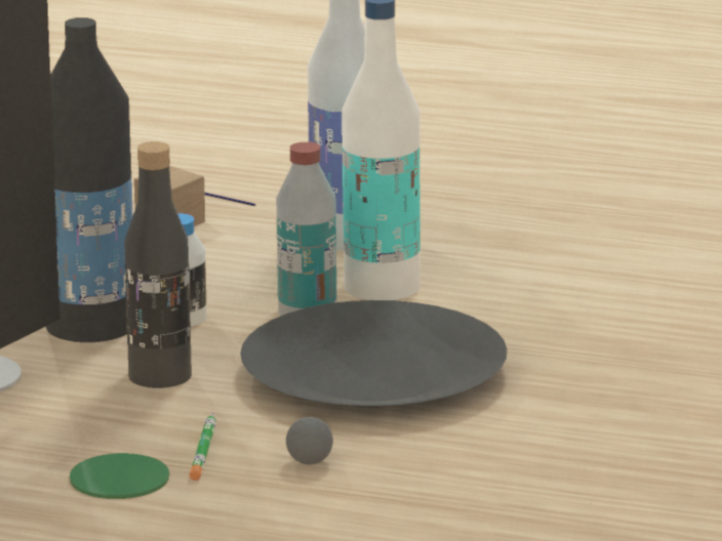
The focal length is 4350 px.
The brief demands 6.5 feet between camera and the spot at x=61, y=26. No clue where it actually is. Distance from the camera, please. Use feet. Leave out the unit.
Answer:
16.6
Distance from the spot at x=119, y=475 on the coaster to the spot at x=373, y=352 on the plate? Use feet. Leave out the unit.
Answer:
1.2
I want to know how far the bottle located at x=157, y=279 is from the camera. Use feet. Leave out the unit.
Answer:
13.3
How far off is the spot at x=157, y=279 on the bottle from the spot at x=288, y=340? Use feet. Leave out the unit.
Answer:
0.6
